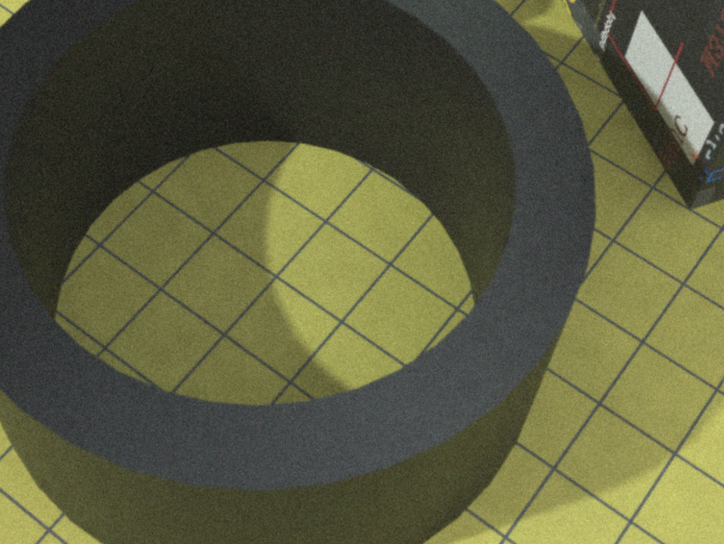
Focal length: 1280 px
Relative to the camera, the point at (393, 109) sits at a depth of 22.9 cm.
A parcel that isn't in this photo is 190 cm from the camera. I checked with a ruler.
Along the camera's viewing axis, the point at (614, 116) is 25.7 cm out.
